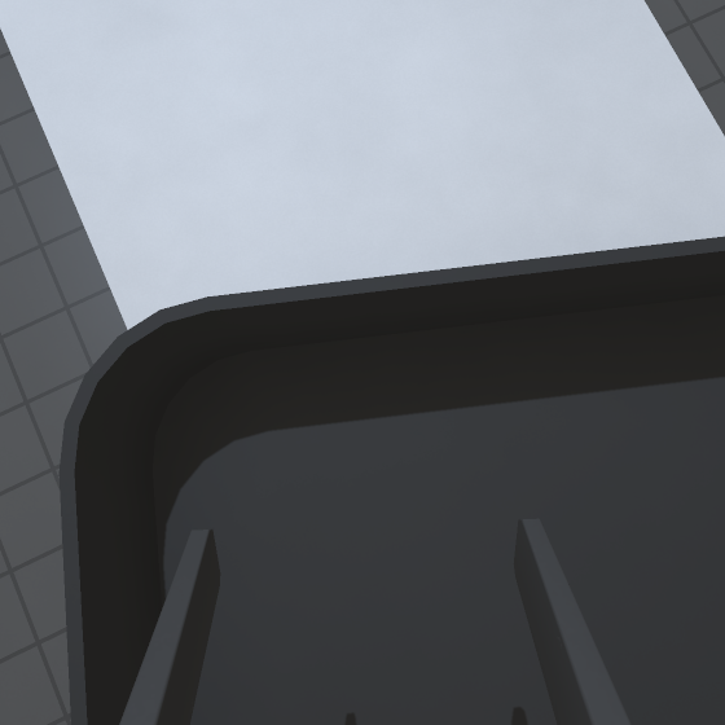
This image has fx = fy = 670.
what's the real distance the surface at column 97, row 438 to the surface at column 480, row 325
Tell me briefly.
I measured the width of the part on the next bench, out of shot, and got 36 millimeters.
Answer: Somewhere around 131 millimeters.
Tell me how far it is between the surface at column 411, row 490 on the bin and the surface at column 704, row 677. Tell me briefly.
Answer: Estimated: 112 millimeters.
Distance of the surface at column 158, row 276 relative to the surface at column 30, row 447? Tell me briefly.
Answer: Roughly 76 millimeters.
